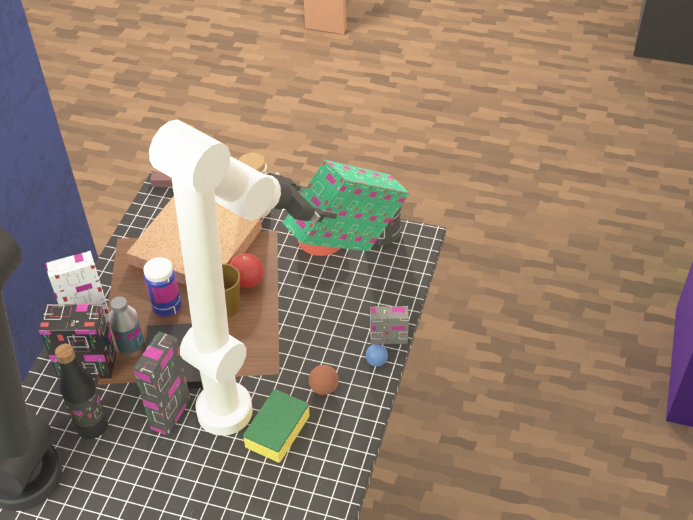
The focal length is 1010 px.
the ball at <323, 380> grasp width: 5cm
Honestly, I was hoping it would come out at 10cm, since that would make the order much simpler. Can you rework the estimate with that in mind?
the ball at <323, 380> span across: 5cm
